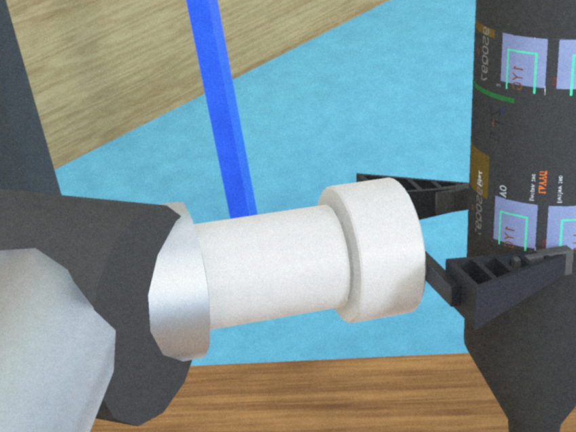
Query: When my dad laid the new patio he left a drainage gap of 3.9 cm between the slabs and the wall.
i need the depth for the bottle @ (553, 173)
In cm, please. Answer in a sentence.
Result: The camera is separated from the bottle @ (553, 173) by 59.9 cm.
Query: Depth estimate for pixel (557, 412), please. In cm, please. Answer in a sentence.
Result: Relative to the camera, pixel (557, 412) sits at a depth of 67.7 cm.
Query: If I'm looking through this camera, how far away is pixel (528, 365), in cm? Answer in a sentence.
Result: The z-distance from the camera to pixel (528, 365) is 64.6 cm.
